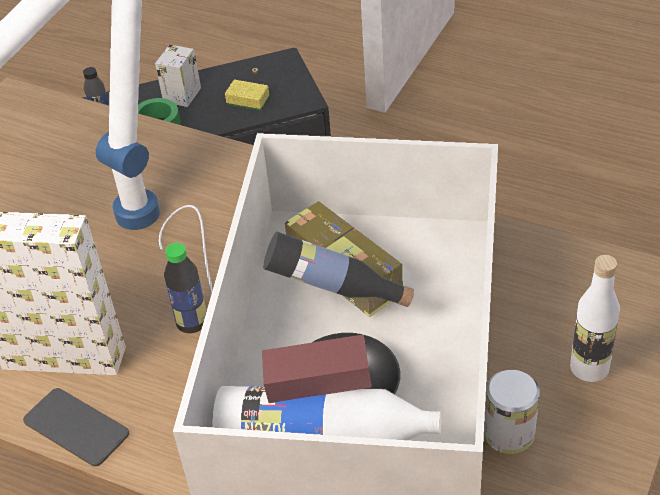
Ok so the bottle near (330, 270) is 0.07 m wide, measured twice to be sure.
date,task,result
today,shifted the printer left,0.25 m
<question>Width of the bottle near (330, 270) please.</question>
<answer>The stated value is 0.07 m.</answer>
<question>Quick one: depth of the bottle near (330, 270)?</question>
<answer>2.02 m.</answer>
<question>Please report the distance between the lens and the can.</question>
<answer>The depth is 1.85 m.</answer>
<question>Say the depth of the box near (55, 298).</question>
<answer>The camera is 1.94 m from the box near (55, 298).</answer>
